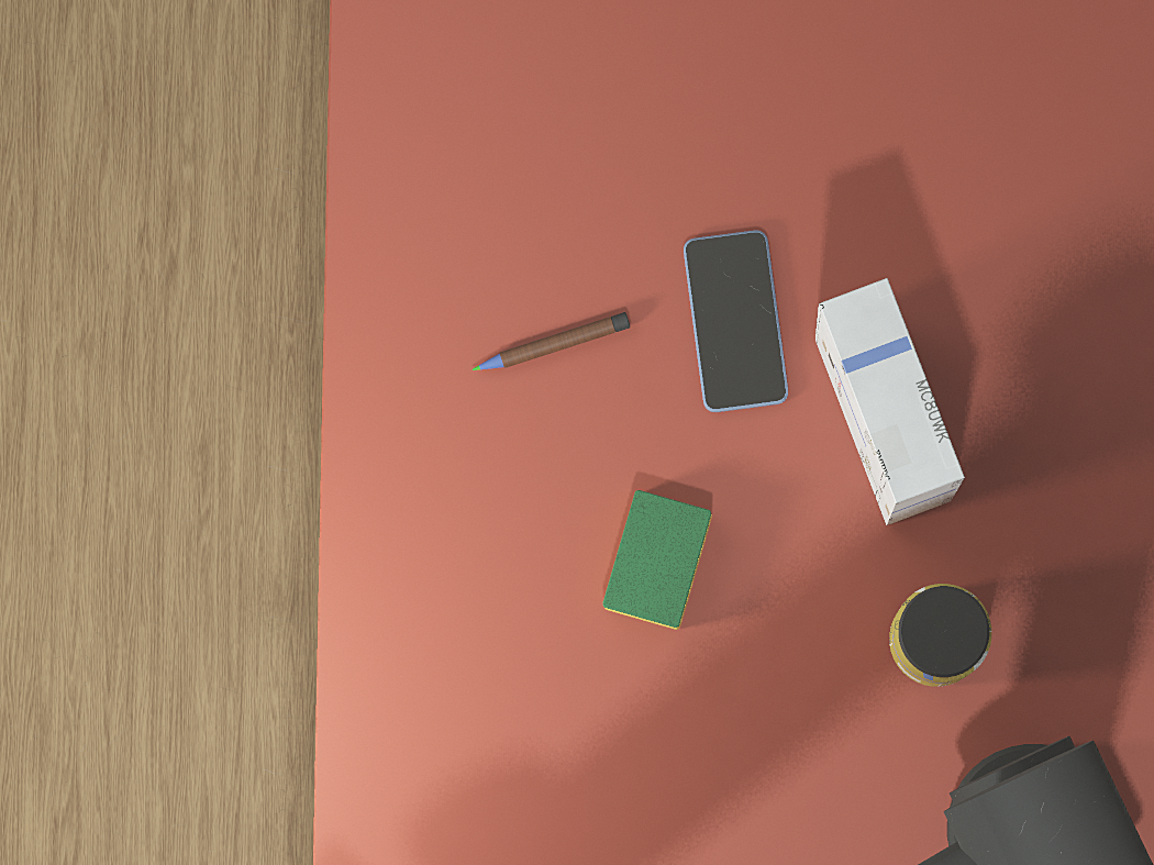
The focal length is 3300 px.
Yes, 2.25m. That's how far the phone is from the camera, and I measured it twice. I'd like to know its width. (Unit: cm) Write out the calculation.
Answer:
Distance from the camera = 225.0 cm (as stated)
Edge pixels: (694, 326), (777, 315)
Span in pixels = sqrt((777 - 694)**2 + (326 - 315)**2) = 84 px
Physical span = distance from the camera * span in pixels / focal length = 225.0 * 84 / 3300 = 5.7 cm
